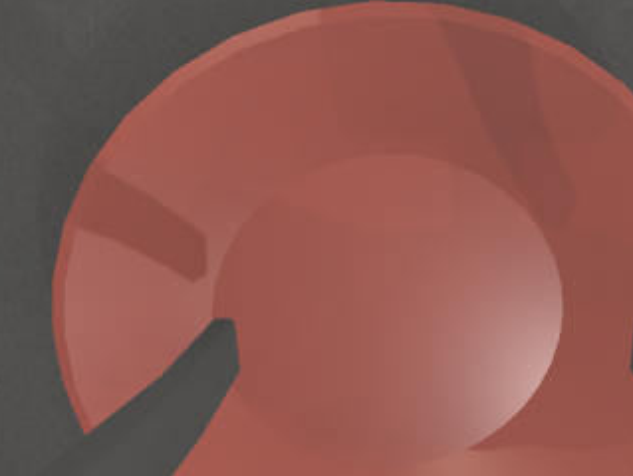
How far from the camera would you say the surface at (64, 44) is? 0.151 m
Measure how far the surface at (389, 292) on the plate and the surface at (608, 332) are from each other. 0.057 m
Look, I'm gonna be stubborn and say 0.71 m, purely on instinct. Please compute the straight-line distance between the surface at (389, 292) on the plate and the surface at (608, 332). 0.057 m
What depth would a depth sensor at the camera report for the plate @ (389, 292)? 0.164 m
